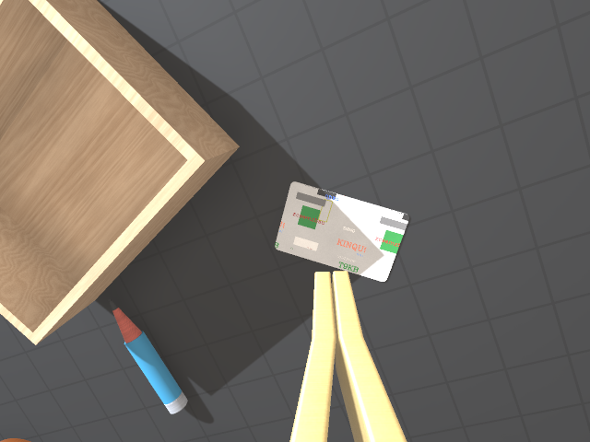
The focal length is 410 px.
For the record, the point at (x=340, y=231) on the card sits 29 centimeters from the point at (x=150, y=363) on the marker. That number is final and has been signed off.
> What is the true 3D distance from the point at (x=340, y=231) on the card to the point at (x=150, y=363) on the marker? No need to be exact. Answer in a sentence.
The point at (x=340, y=231) on the card and the point at (x=150, y=363) on the marker are 29 centimeters apart.
